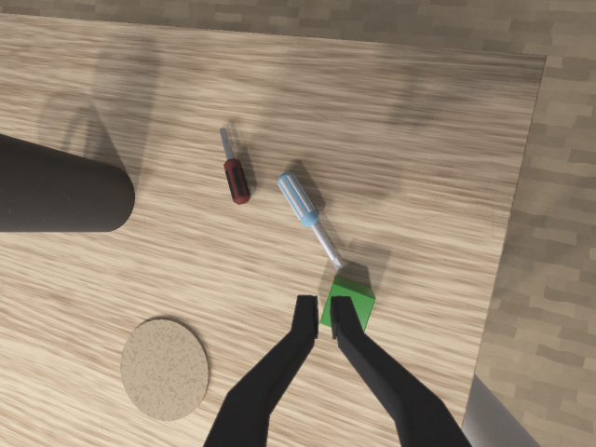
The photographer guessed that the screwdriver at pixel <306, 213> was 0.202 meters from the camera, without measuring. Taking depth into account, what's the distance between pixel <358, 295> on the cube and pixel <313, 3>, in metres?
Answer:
1.184 meters.
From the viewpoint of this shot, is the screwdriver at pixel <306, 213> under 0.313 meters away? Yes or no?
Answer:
Yes.
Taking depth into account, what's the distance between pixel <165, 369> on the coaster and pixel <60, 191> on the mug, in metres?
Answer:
0.181 meters.
